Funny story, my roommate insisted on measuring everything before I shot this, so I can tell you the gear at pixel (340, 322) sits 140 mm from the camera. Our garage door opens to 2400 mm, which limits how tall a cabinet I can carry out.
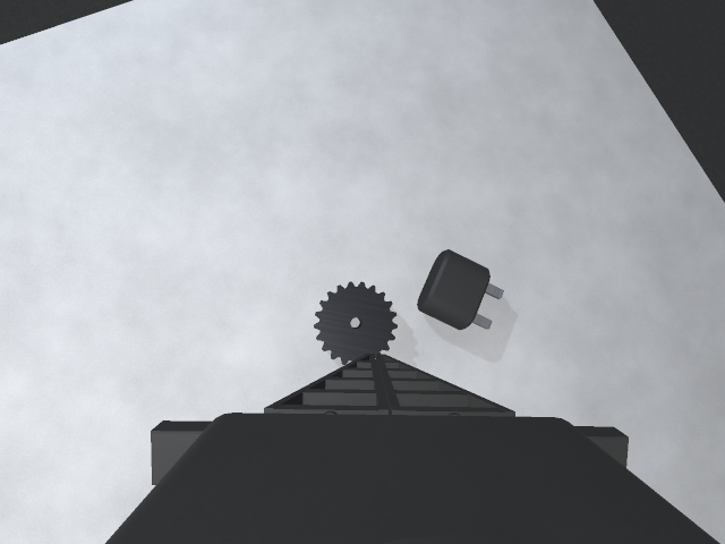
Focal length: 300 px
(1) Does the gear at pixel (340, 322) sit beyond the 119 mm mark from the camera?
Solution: yes
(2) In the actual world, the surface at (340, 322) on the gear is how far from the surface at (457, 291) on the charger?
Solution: roughly 56 mm
